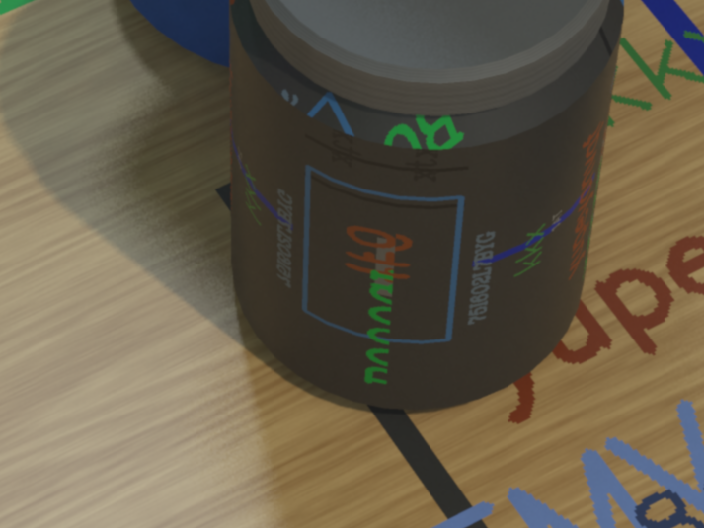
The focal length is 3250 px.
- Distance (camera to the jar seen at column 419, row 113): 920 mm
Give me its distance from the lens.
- 920 mm
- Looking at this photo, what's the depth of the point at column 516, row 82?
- about 917 mm
